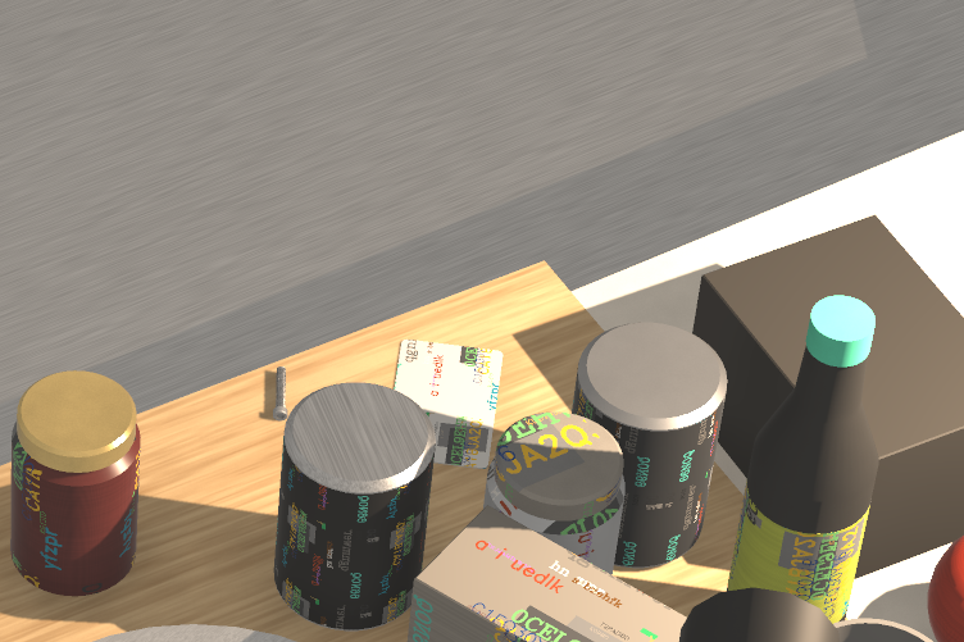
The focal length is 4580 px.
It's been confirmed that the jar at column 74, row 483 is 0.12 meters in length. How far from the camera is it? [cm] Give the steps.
True size ≈ 12.0 cm, as given
Endpoints: (73, 595), (77, 371)
Apparent size = √((77 - 73)² + (595 - 371)²) = 224 px
Distance from the camera = focal length · true size / apparent size = 4580 · 12.0 / 224 = 245.4 cm
